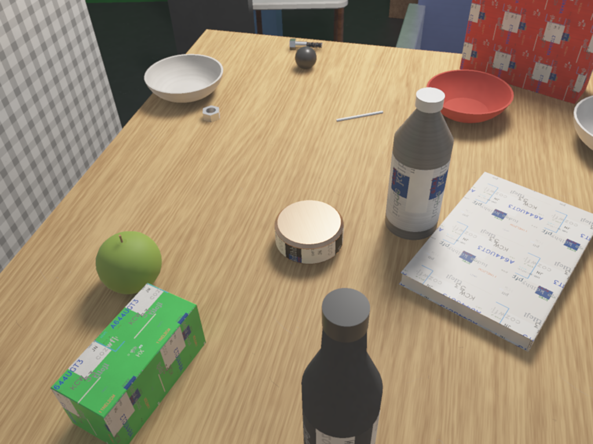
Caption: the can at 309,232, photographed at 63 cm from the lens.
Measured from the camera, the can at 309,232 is 63 cm away.
